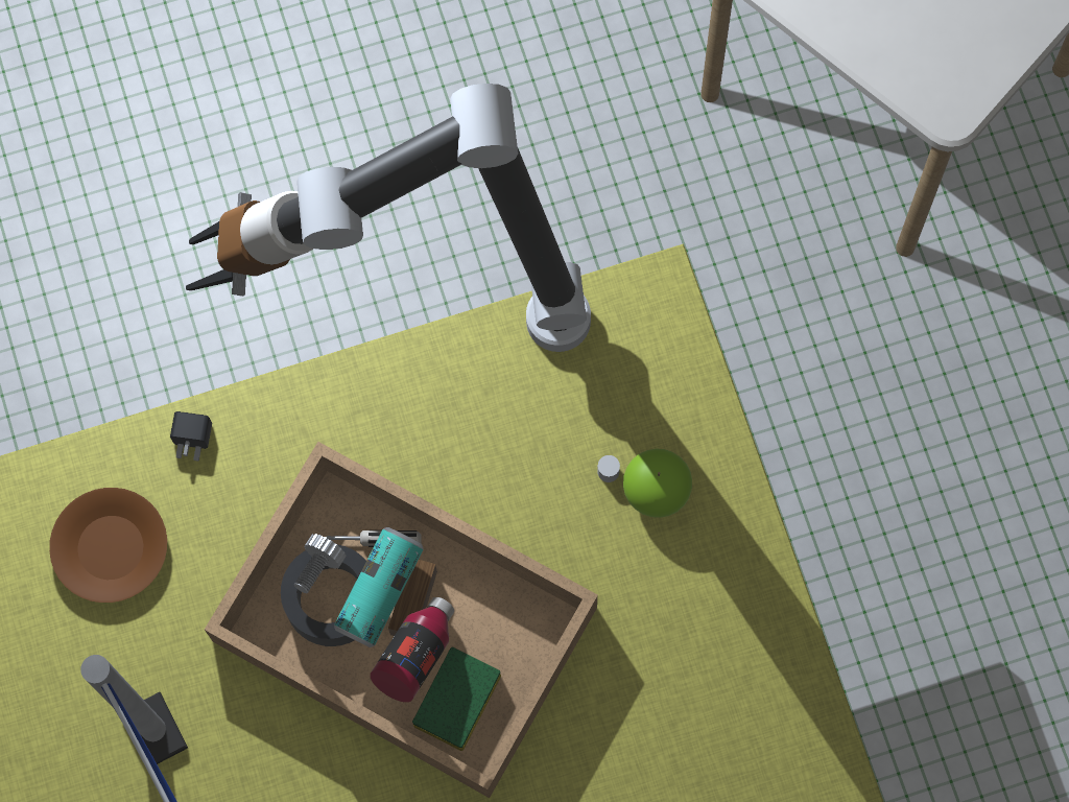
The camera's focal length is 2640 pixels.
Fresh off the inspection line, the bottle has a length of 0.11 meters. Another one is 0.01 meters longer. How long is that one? 0.12 meters
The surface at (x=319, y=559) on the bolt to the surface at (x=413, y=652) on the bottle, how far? Approximately 0.14 meters
